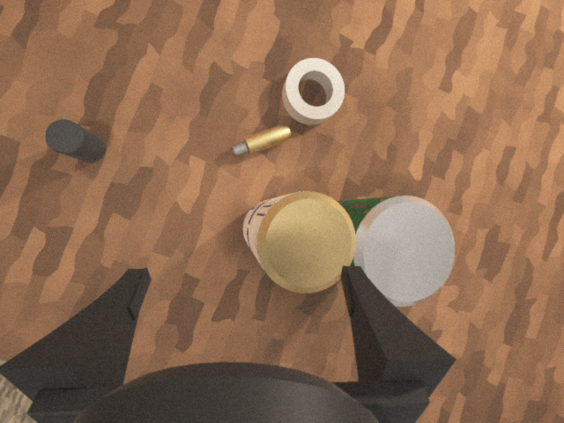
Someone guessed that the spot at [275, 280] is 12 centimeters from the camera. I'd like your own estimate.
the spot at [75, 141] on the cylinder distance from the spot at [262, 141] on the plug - 13.9 centimeters
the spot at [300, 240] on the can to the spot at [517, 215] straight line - 30.6 centimeters
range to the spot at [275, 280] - 15.8 centimeters
